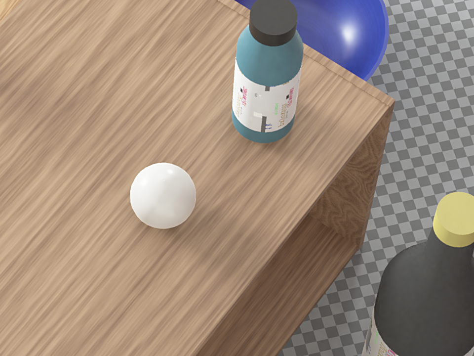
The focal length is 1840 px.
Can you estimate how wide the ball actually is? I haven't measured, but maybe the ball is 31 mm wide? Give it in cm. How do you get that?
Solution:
Depth ≈ 118.9 cm
Edge pixels: (130, 196), (195, 196)
Apparent span = 195 − 130 = 65 px
Physical span = depth × apparent span / focal length = 118.9 × 65 / 1840 = 4.2 cm
